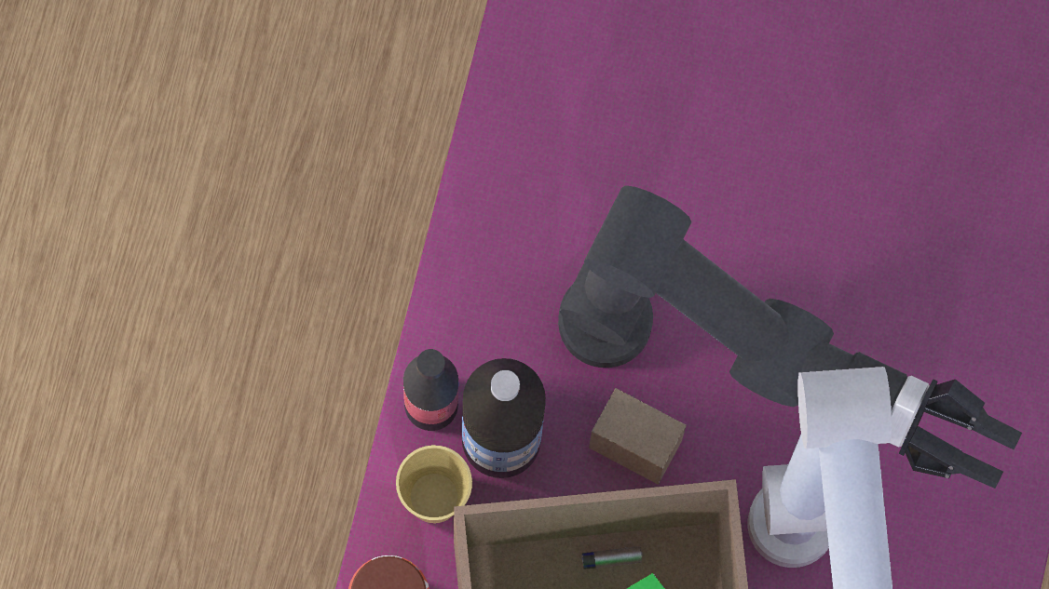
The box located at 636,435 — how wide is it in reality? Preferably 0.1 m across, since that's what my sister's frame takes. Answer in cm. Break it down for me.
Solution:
Distance from the camera ≈ 475.8 cm
Endpoints: (600, 416), (673, 455)
Span in the image = √((673 − 600)² + (455 − 416)²) = 83 px
Focal length ≈ 4360 px
Physical span = distance from the camera × span in the image / focal length = 475.8 × 83 / 4360 = 9.1 cm
